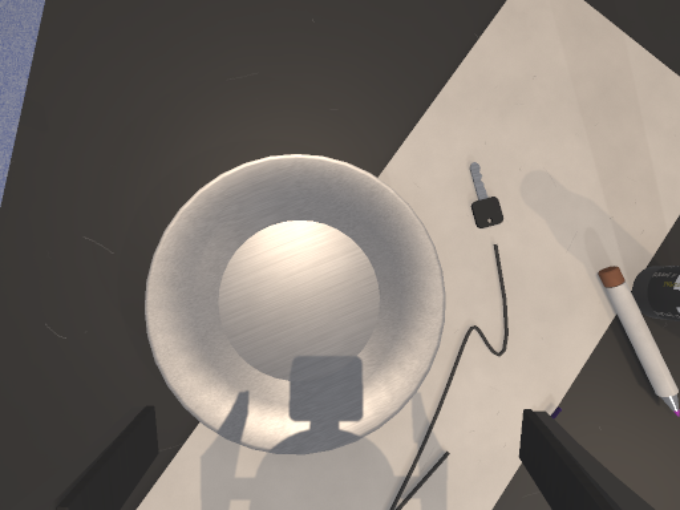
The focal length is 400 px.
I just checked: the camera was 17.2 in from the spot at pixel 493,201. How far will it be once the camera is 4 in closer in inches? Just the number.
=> 13.2
